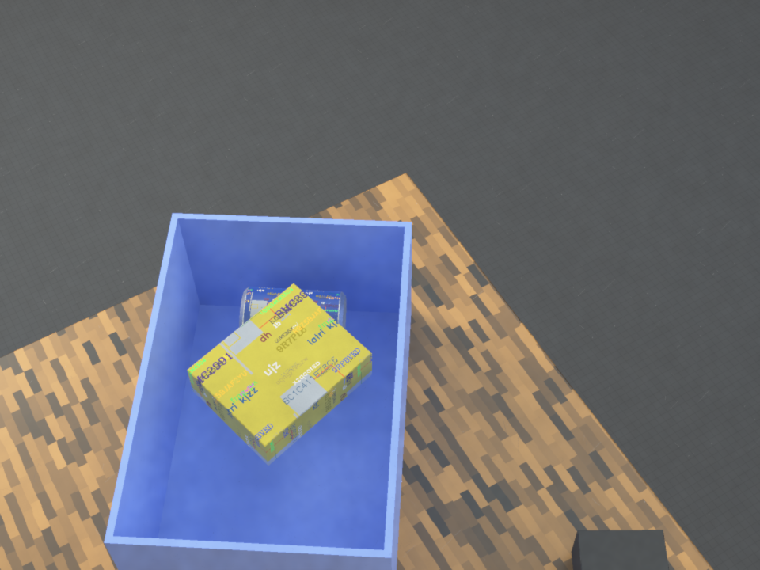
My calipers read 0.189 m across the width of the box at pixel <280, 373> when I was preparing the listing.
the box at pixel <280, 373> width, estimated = 0.189 m
